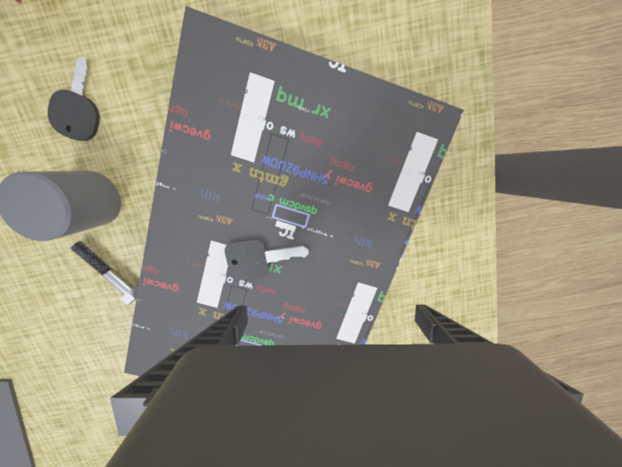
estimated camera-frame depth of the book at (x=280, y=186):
158 mm
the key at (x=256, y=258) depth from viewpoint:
165 mm
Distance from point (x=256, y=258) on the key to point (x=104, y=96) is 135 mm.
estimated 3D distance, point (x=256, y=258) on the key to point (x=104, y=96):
135 mm
